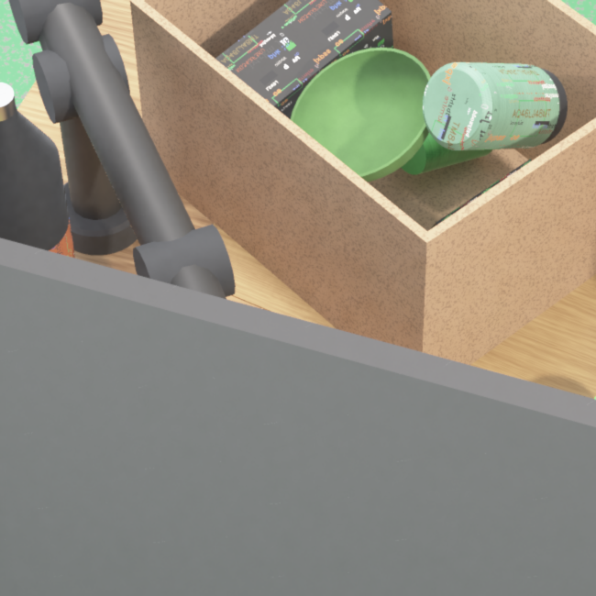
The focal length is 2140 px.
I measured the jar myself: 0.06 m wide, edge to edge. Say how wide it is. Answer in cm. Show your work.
True span = 6.0 cm (as stated)
Answer: 6.0 cm
